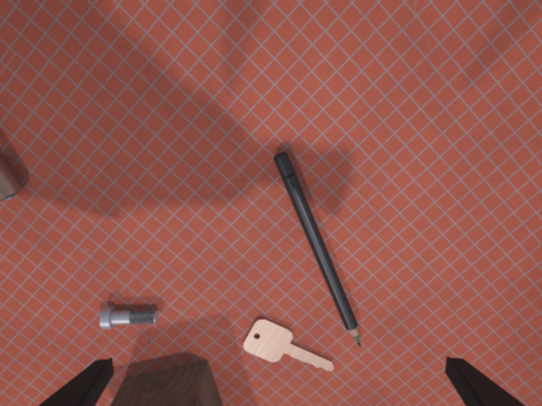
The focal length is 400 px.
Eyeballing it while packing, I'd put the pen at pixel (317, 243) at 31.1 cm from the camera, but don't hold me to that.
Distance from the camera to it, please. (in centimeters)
About 21.5 cm.
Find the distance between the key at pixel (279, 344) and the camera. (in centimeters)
23.9 cm, roughly.
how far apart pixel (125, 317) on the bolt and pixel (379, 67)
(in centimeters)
Looks like 19.2 cm.
